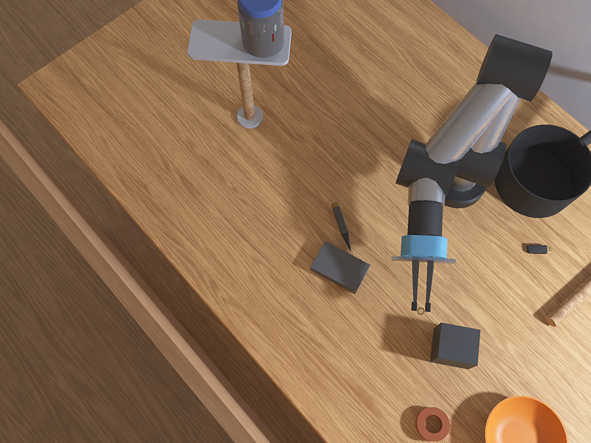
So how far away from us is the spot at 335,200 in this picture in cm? approximately 123.7 cm
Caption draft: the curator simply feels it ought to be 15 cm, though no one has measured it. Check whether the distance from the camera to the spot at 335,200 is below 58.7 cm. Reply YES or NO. NO
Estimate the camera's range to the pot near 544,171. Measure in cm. approximately 125.8 cm
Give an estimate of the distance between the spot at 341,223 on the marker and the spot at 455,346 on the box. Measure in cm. approximately 32.6 cm
